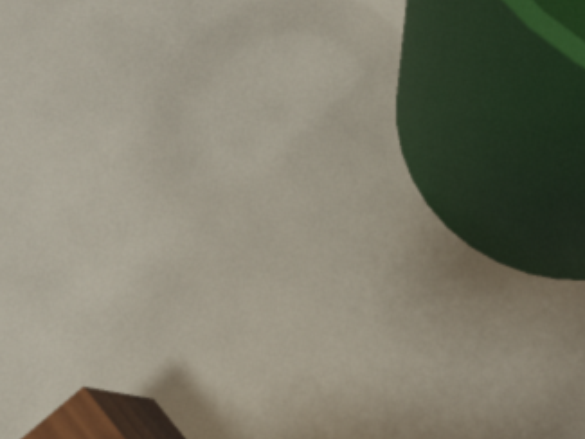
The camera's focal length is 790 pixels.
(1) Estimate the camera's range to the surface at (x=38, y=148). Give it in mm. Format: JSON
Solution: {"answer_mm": 208}
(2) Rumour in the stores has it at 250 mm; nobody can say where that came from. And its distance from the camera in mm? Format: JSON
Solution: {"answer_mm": 208}
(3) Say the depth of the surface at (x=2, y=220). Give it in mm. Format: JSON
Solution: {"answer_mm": 204}
